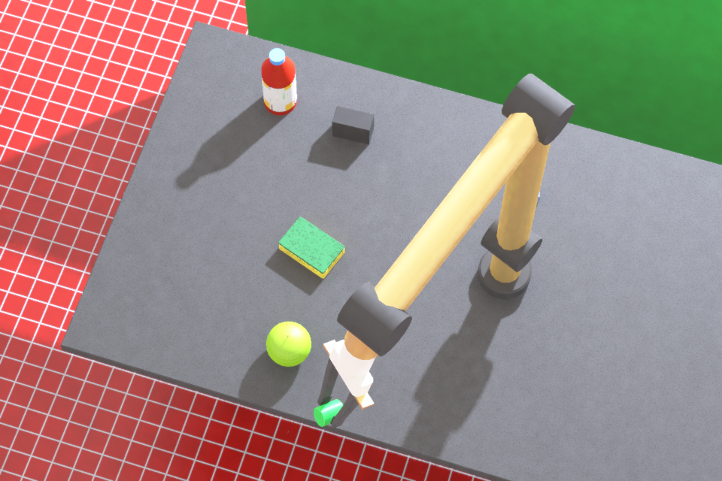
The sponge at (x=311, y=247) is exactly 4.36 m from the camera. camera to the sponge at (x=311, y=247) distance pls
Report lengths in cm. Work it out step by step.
Depth ≈ 436.0 cm (given)
So the depth is 436.0 cm.
